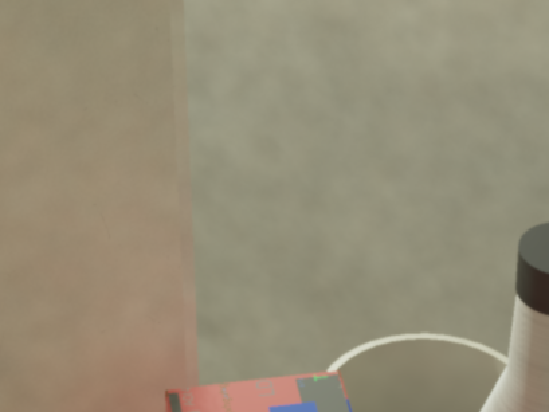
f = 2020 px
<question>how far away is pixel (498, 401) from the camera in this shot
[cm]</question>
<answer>69.9</answer>
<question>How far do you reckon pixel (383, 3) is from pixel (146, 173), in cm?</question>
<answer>48.3</answer>
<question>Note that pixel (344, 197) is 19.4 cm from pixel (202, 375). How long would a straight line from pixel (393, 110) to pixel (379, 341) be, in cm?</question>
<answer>34.8</answer>
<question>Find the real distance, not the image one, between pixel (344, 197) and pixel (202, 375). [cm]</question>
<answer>19.4</answer>
